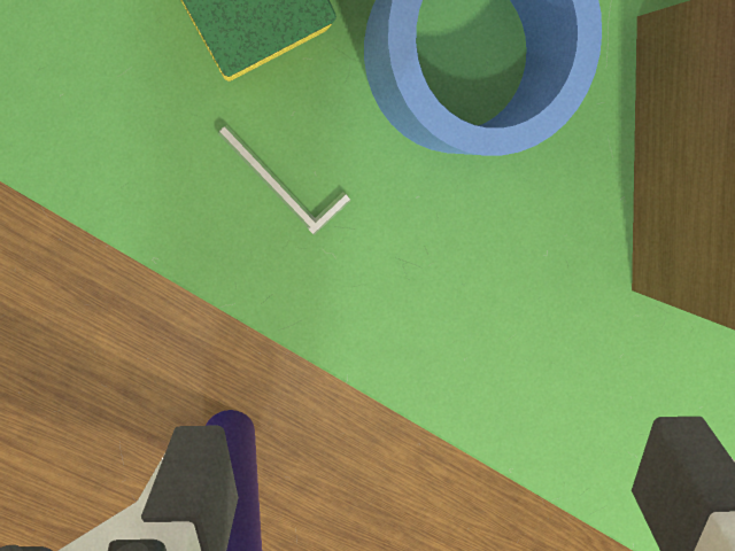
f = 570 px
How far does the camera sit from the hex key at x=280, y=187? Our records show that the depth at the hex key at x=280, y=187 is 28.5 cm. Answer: 28.5 cm.
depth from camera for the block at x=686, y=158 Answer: Approximately 29.2 cm.
